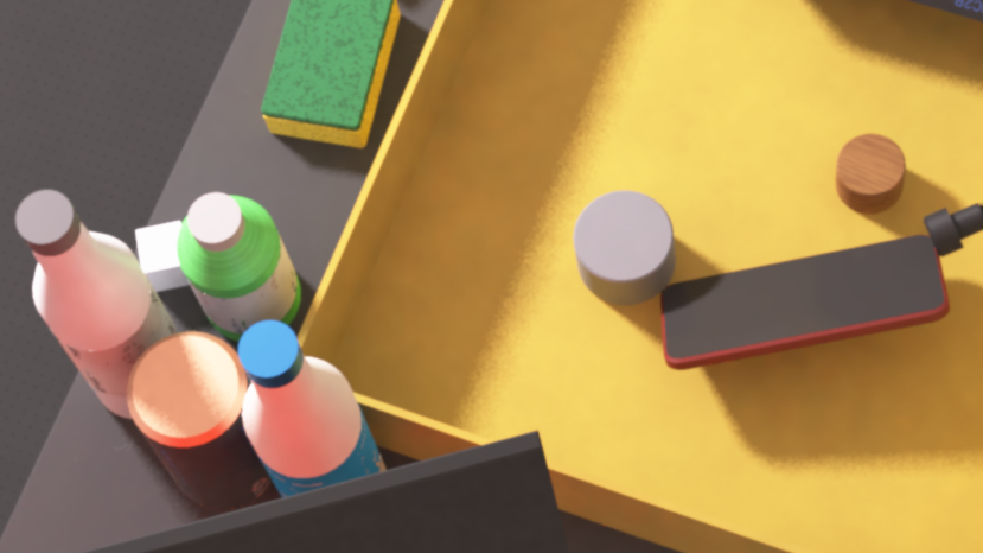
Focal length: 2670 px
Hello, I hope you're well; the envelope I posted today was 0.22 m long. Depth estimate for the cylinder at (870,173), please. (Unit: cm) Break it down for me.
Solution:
Actual span ≈ 3.8 cm
Opposite edges: (836, 173), (904, 173)
Span in pixels = 904 - 836 = 68 px
Distance = focal length × actual span / span in pixels = 2670 × 3.8 / 68 = 149.2 cm
